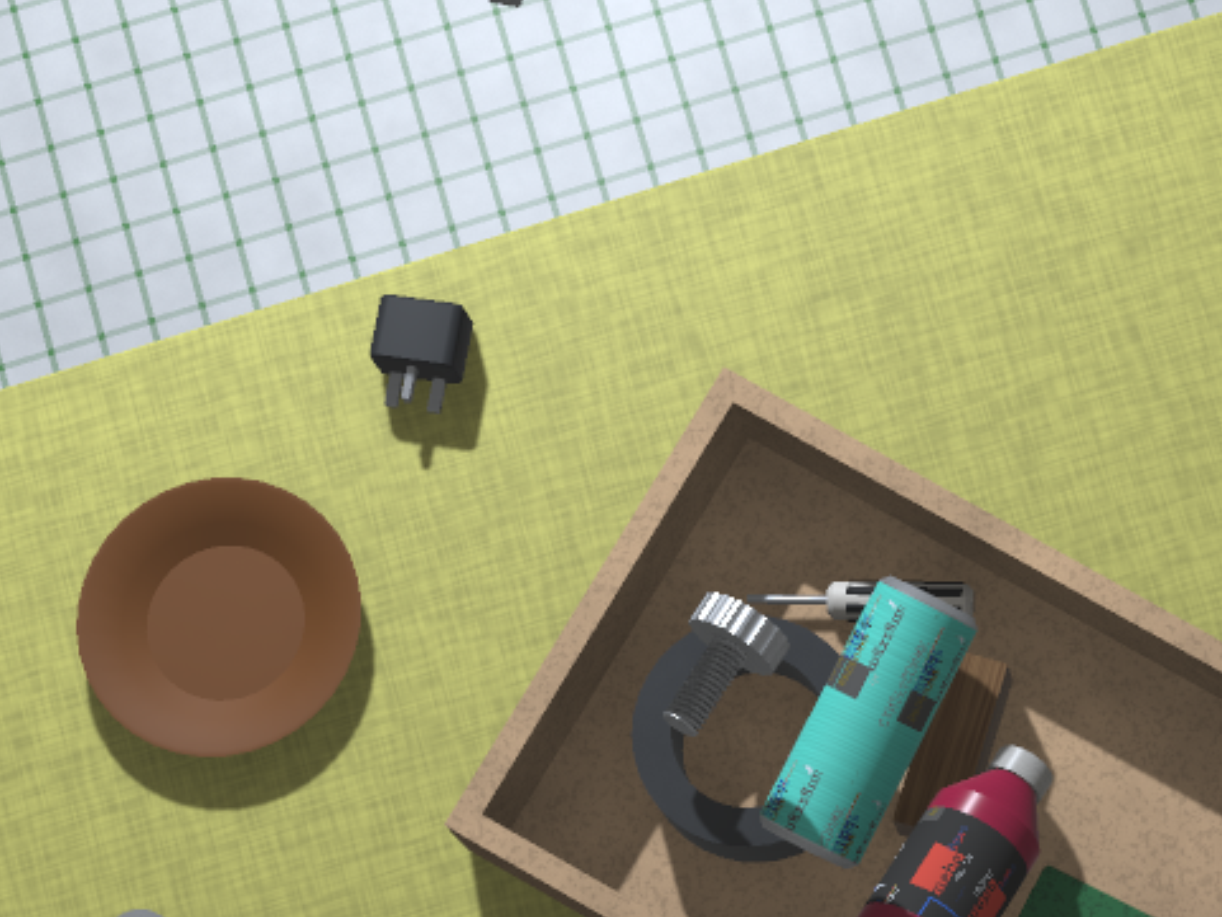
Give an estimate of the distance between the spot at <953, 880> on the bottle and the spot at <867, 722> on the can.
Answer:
0.09 meters.
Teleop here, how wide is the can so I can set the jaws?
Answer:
0.05 meters.
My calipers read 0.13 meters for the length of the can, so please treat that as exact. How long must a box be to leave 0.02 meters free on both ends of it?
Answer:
0.17 meters.
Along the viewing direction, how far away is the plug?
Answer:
2.47 meters.
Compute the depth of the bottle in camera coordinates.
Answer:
2.32 meters.
